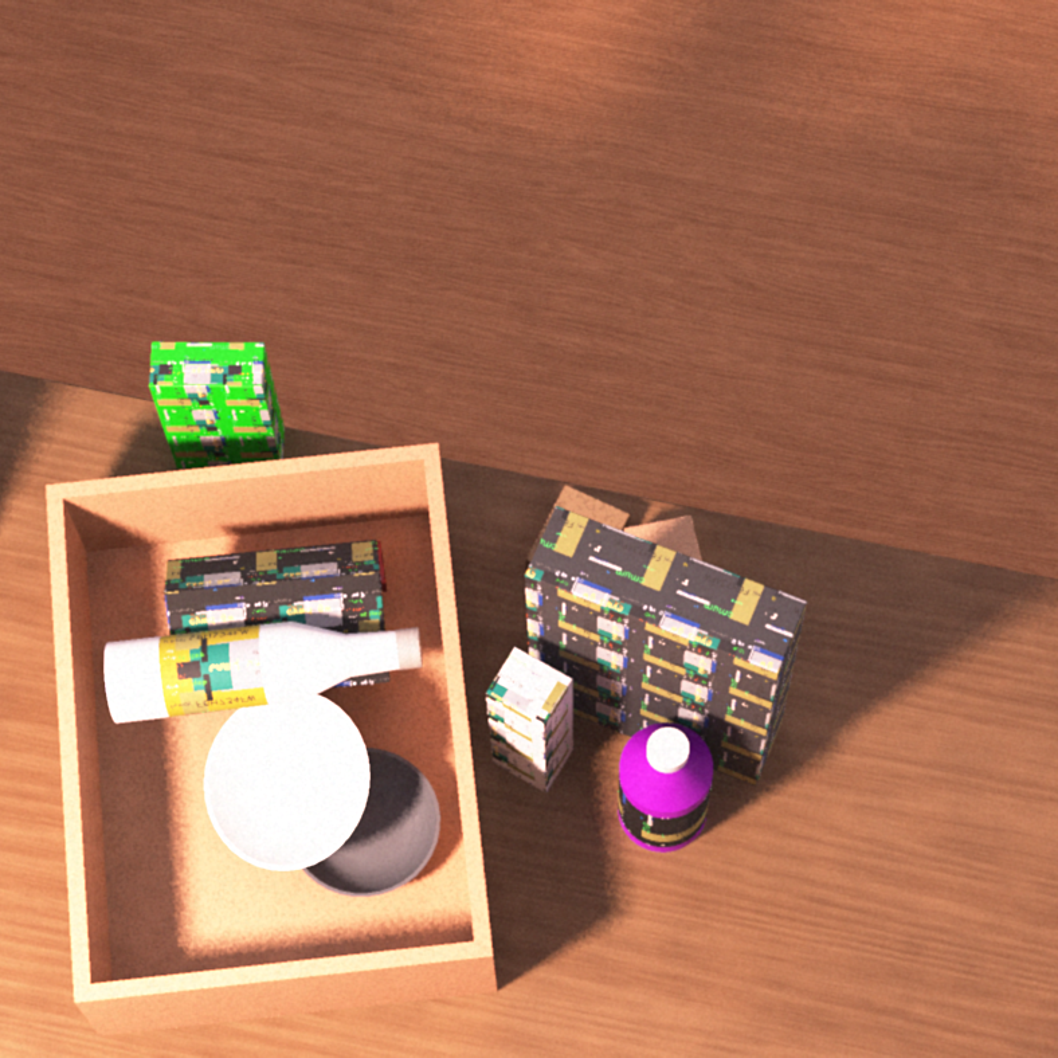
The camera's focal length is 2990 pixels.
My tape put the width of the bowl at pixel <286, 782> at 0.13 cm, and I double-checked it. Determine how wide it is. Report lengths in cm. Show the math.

0.13 cm can't be right, so I'll go by the picture.
Depth ≈ 225.3 cm
Opposite edges: (207, 800), (368, 769)
Apparent size = √((368 - 207)² + (800 - 769)²) = 164 px
True size = depth × apparent size / focal length = 225.3 × 164 / 2990 = 12.4 cm
